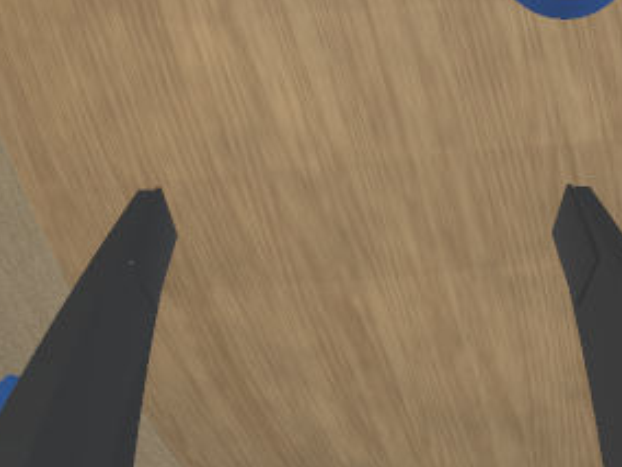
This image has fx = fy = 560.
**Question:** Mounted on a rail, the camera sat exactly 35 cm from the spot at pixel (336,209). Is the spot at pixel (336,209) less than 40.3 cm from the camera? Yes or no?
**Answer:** yes

